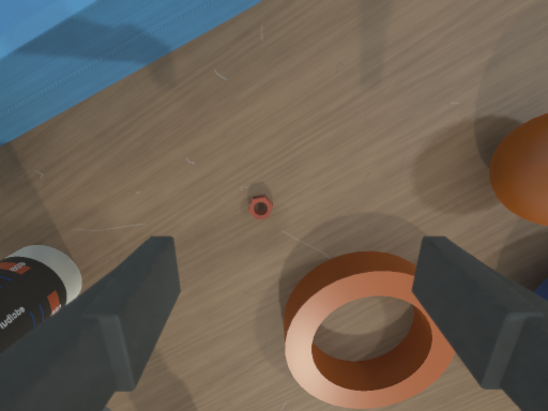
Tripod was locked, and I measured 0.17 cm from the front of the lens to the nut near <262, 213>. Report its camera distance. I think there's been a mix-up: it looks like 0.17 metres, not 0.17 cm.
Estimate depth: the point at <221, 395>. about 0.22 metres
